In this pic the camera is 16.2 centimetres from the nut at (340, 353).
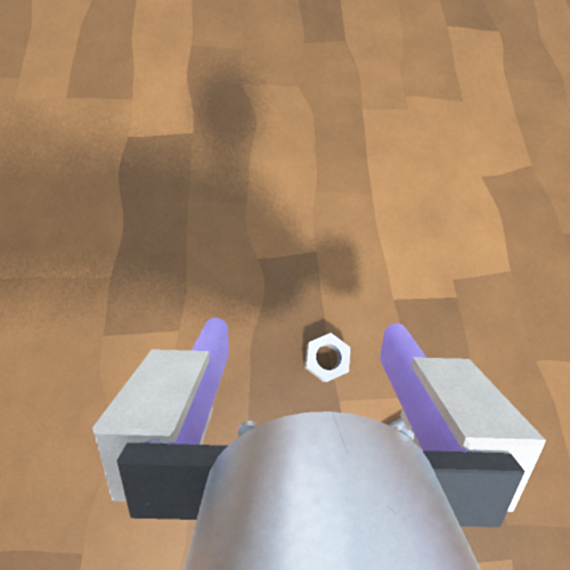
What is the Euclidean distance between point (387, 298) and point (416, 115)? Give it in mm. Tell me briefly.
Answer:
A straight line from point (387, 298) to point (416, 115) would be 139 mm long.
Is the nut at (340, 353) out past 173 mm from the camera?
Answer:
no
